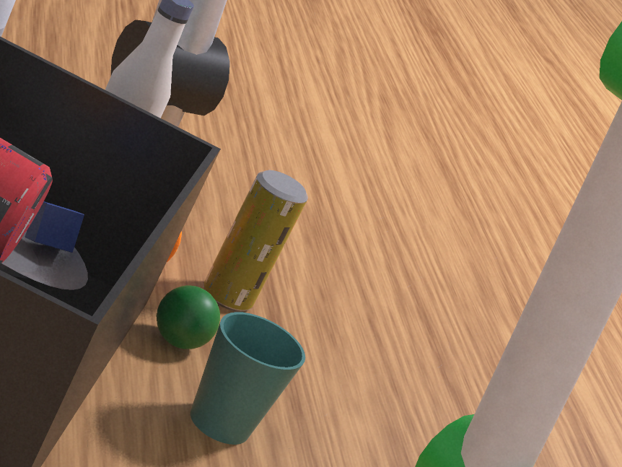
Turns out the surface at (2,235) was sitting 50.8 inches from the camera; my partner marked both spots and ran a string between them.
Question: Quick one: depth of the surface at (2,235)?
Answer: 50.8 inches, going by the figure you gave.

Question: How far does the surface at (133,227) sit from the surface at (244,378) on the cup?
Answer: I get 10 inches.

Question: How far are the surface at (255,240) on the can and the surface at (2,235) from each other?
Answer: Straight line: 18.1 inches.

